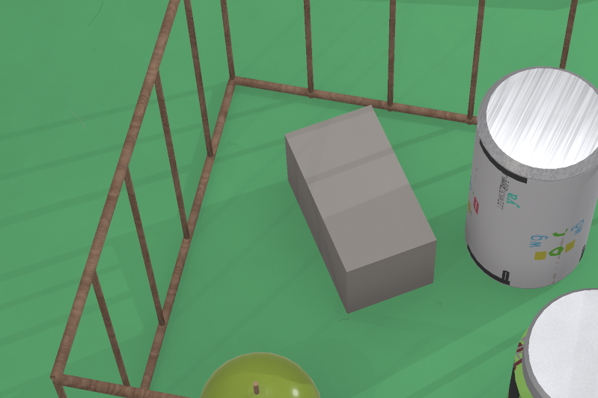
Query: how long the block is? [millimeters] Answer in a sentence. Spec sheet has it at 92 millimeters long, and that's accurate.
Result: I'll go with the given 92 mm.
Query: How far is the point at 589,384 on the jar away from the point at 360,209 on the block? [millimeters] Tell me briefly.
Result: 155 mm
